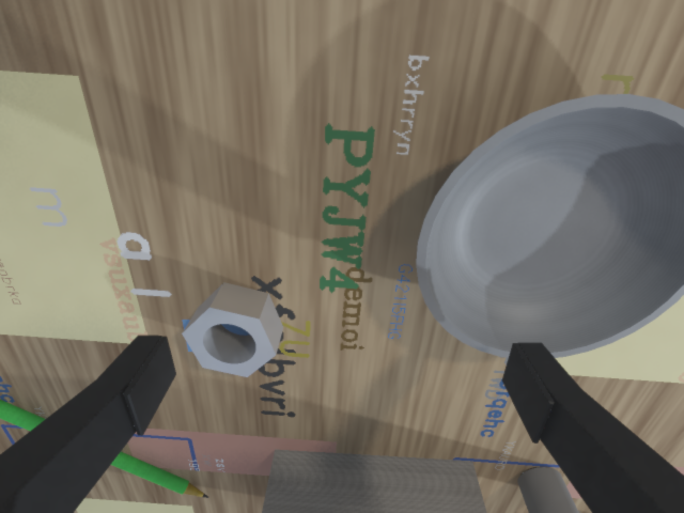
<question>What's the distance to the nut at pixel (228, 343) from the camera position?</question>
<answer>15.8 cm</answer>
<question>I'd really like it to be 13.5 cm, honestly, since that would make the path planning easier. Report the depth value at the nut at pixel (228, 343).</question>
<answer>15.8 cm</answer>
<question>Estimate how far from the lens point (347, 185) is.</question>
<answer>12.9 cm</answer>
